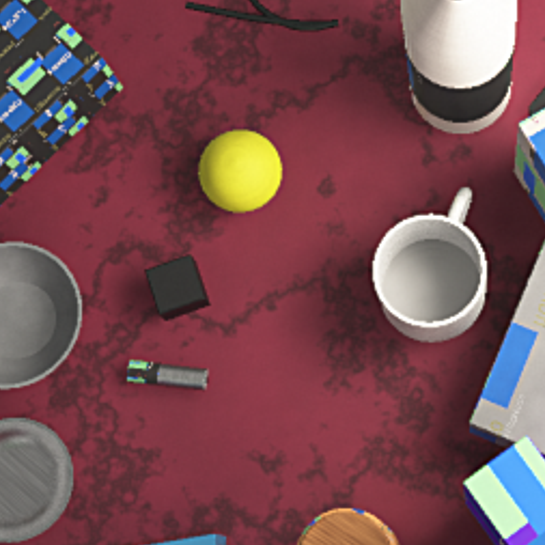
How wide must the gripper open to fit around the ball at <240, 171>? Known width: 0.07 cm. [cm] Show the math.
0.07 cm can't be right, so I'll go by the picture.
Distance ≈ 160.6 cm
Edges: (199, 170), (281, 170)
Apparent span = 281 − 199 = 82 px
Focal length ≈ 1920 px
Actual span = distance × apparent span / focal length = 160.6 × 82 / 1920 = 6.9 cm
